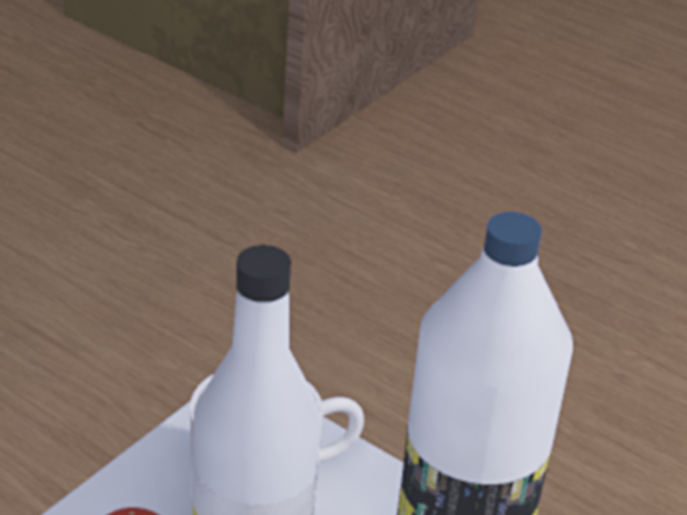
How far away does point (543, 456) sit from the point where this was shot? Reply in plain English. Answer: It's 96.4 cm away.
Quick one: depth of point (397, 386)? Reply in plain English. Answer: The camera is 215.6 cm from point (397, 386).
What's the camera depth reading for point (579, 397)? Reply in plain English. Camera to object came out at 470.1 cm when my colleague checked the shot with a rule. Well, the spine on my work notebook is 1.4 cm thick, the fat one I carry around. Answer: 470.1 cm.
